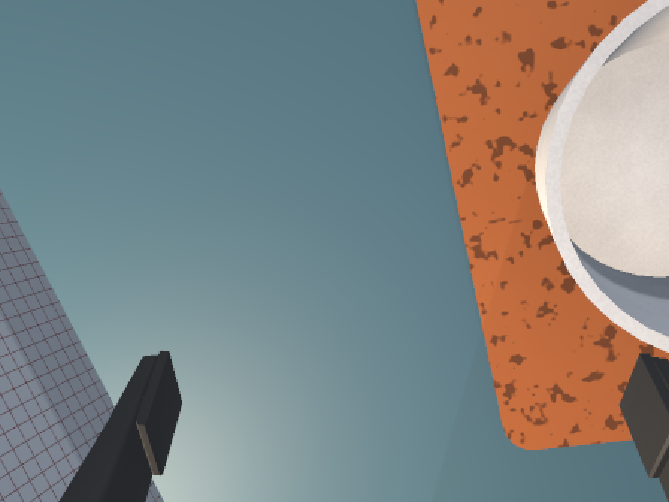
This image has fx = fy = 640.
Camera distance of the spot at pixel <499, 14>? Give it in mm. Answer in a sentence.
It's about 212 mm away.
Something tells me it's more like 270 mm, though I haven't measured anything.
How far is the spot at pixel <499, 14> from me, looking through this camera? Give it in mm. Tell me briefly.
Roughly 212 mm from the viewpoint.
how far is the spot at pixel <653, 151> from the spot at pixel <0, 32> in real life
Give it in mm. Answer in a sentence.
It's about 247 mm.
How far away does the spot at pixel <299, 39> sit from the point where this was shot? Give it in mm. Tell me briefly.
Around 233 mm.
